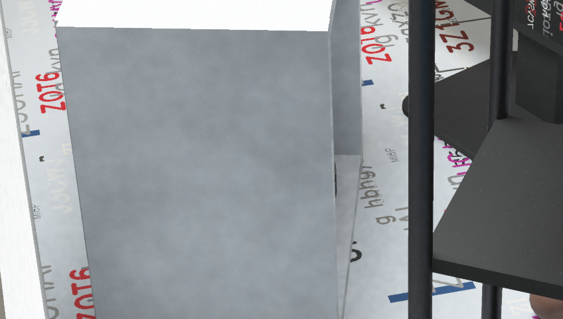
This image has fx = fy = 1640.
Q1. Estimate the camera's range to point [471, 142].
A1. 1577mm

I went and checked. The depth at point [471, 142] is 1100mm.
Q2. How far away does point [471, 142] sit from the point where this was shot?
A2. 1100mm

